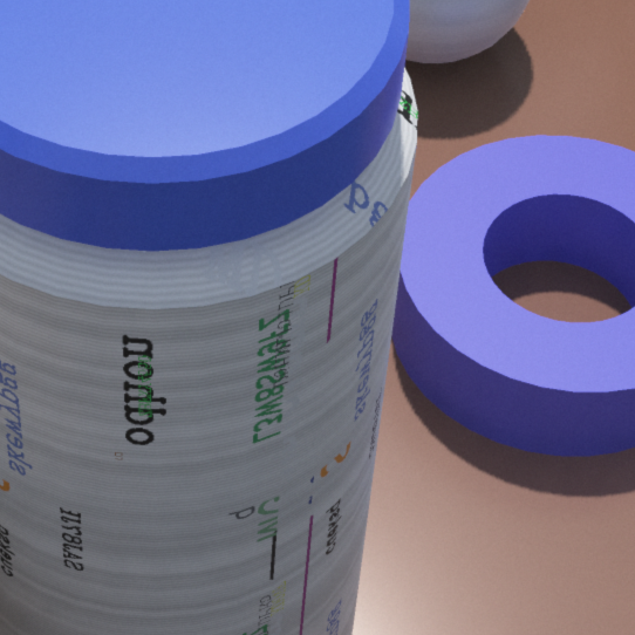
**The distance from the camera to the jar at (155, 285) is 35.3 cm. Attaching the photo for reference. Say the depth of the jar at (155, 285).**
35.3 cm

